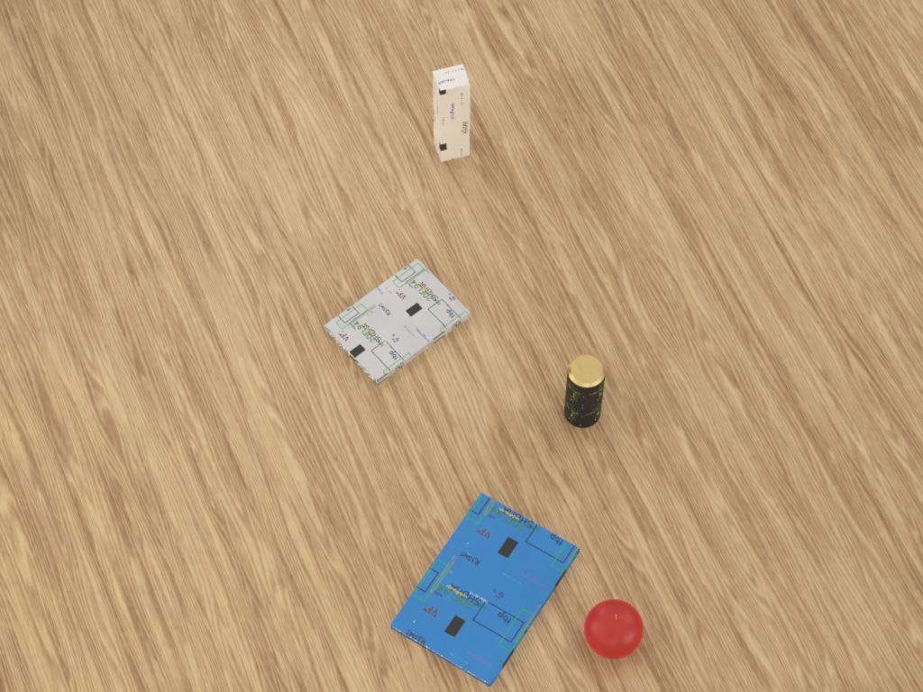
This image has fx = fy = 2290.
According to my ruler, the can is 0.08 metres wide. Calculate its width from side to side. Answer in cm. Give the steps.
Real span = 8.0 cm (from the question)
No estimate is needed, so the answer is 8.0 cm.
